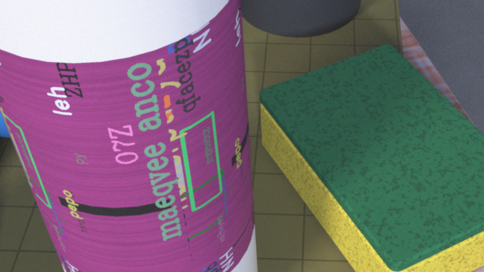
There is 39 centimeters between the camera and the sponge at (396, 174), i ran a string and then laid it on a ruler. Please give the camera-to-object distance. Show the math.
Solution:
Depth ≈ 39.0 cm (as stated)
No estimate is needed, so the answer is 39.0 cm.
